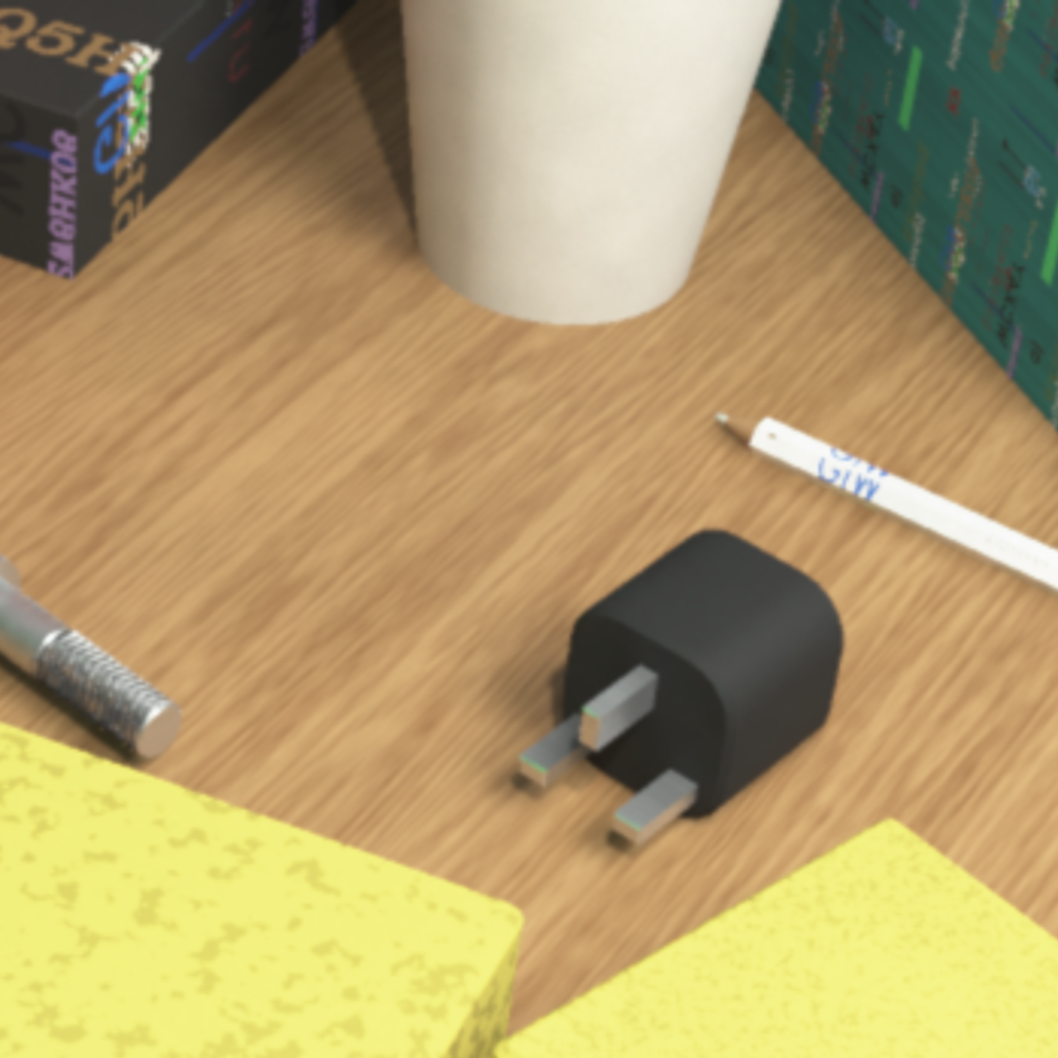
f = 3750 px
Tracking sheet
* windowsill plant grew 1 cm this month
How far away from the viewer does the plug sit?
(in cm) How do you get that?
Real size ~ 5.4 cm
Edges: (588, 760), (813, 580)
Size in pixels = sqrt((813 - 588)**2 + (760 - 580)**2) = 288 px
Depth = focal length * real size / size in pixels = 3750 * 5.4 / 288 = 70.3 cm
